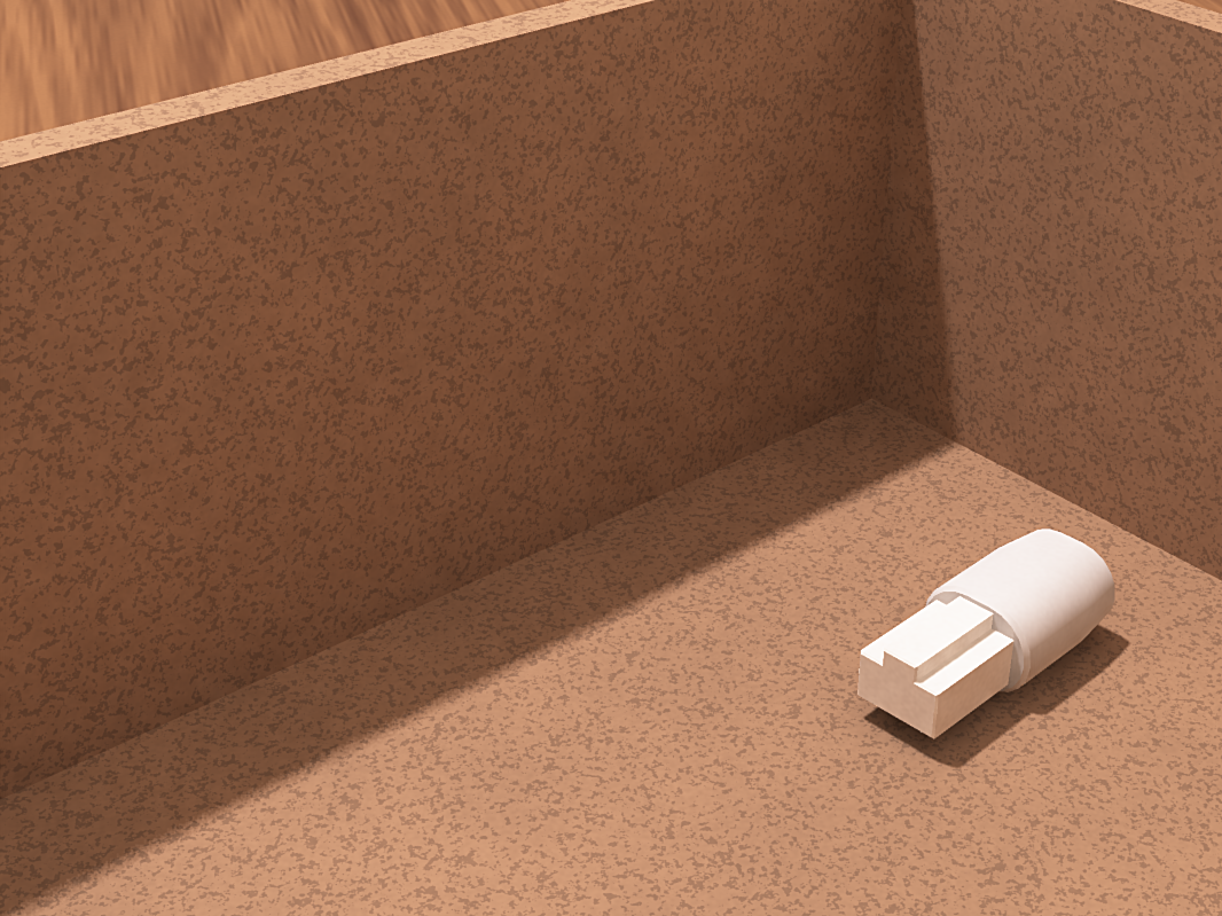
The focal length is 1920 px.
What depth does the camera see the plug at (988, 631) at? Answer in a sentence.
I'd say 22.9cm.

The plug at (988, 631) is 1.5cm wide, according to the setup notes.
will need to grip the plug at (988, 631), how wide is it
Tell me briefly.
Based on your figure, 1.5cm.

